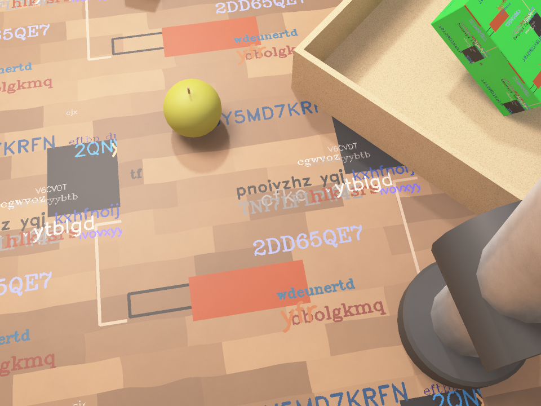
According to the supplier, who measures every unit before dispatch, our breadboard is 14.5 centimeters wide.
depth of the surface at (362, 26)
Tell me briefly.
Approximately 76.2 centimeters.

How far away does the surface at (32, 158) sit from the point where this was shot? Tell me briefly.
68.5 centimeters, roughly.

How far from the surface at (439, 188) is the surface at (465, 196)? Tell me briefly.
Somewhere around 3.4 centimeters.

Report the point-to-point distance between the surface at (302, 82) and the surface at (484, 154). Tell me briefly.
Approximately 23.5 centimeters.

